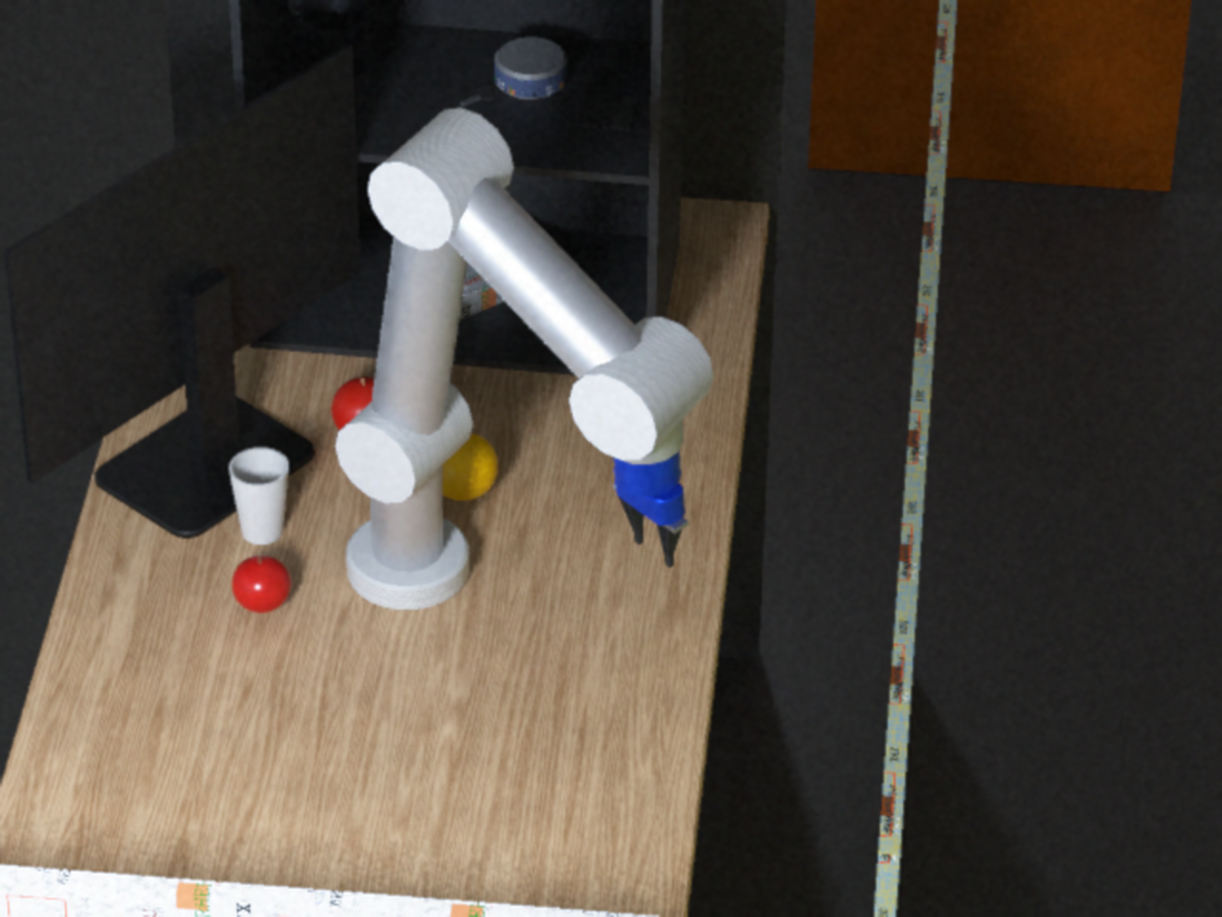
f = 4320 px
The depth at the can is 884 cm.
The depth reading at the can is 884 cm.
